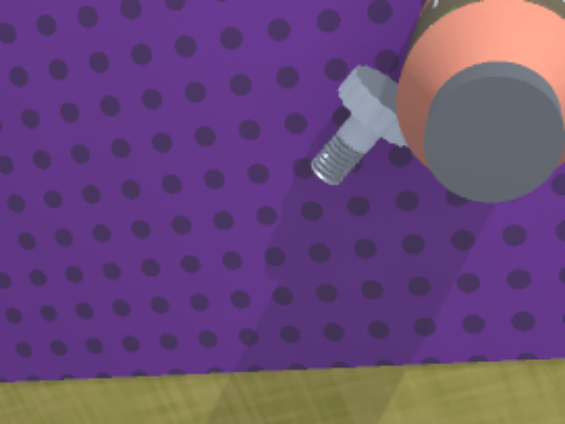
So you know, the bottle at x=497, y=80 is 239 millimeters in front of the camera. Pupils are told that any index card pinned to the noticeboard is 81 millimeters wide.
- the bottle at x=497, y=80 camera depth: 239 millimeters
